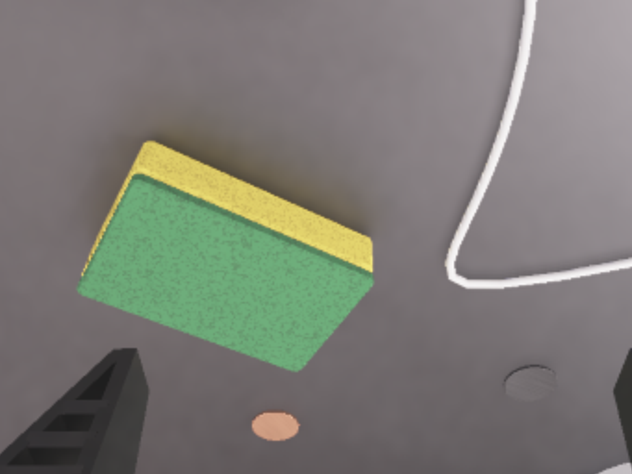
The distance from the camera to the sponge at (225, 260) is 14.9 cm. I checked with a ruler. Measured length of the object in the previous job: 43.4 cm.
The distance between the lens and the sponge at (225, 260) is 14.9 cm.
